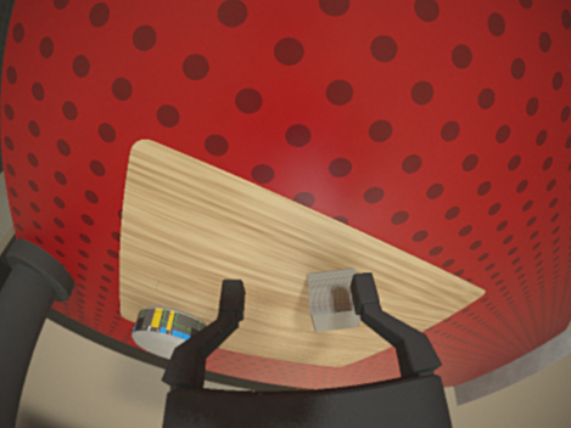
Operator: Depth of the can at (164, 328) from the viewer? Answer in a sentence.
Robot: I'd estimate 21 centimetres.
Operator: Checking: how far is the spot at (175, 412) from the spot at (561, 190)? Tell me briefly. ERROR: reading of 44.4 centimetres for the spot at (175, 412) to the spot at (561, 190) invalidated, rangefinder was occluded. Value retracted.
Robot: Just about 27.4 centimetres.
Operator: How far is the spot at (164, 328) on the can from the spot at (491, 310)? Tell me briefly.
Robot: approx 39.5 centimetres
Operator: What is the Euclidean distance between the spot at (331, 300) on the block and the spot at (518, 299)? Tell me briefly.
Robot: About 31.6 centimetres apart.
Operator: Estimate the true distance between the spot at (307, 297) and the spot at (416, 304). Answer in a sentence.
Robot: My estimate is 11.4 centimetres.
